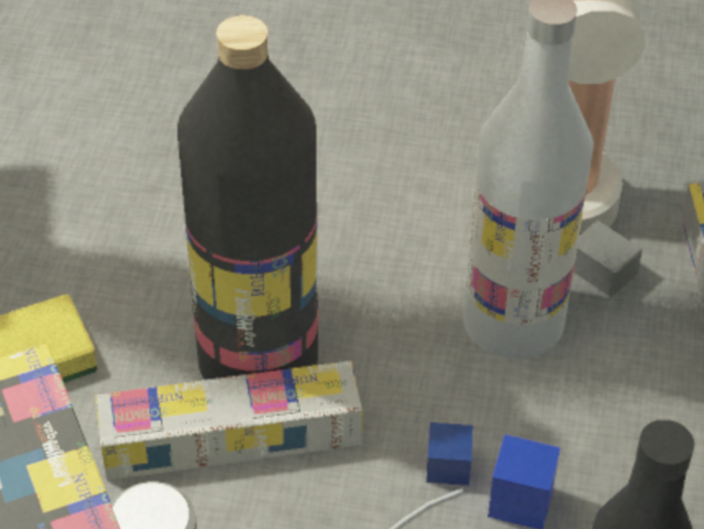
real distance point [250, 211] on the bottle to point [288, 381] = 0.162 m
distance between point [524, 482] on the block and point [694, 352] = 0.21 m
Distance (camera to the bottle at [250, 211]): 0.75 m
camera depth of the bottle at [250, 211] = 0.75 m
